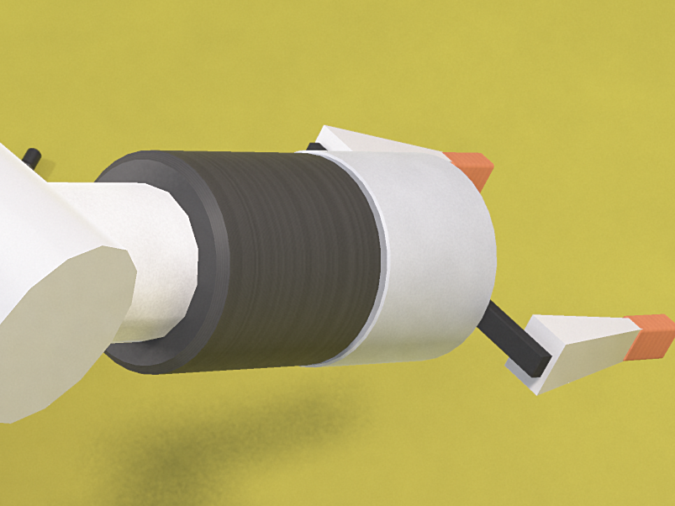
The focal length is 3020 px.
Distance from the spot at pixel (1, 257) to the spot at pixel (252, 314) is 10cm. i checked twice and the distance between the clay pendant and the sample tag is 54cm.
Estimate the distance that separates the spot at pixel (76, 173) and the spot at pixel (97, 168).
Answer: 0.9cm
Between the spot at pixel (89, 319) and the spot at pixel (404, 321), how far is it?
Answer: I get 13.2cm.
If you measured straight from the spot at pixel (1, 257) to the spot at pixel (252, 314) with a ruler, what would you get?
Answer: It's 10cm.
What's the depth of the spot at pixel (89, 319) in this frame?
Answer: The depth is 82.6cm.
